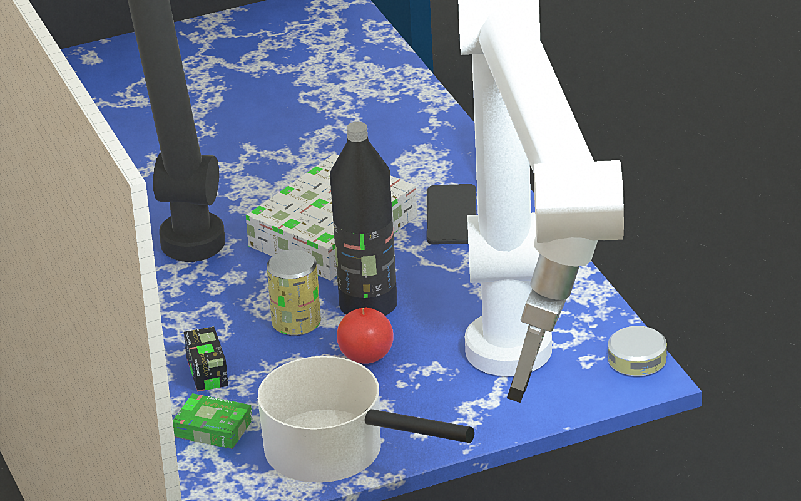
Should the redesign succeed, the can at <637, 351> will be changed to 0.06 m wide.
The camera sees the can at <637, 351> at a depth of 4.31 m.
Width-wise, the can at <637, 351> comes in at 0.08 m.
